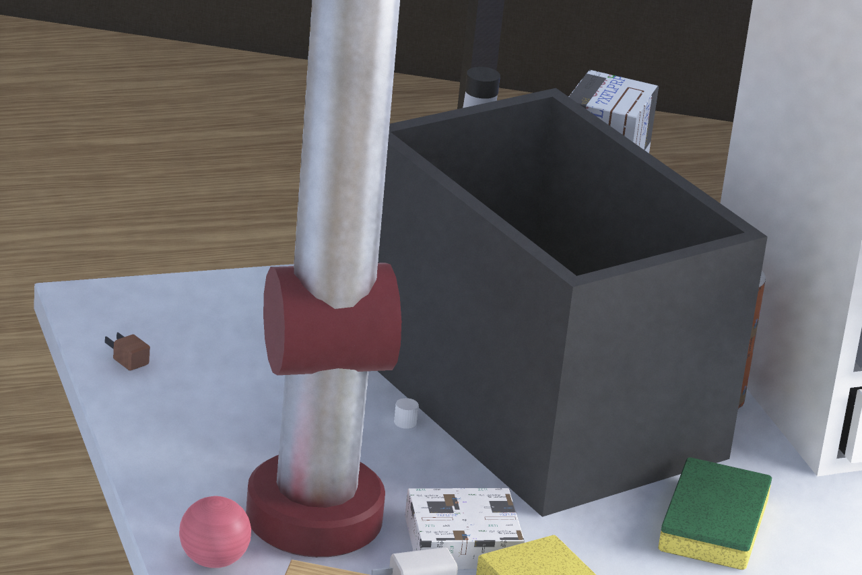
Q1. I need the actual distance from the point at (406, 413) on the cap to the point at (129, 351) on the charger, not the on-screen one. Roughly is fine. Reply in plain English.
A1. The Euclidean distance from the point at (406, 413) on the cap to the point at (129, 351) on the charger measures 25 cm.

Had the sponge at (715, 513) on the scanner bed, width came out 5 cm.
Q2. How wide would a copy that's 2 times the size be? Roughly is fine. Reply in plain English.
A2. It works out to 10 cm.

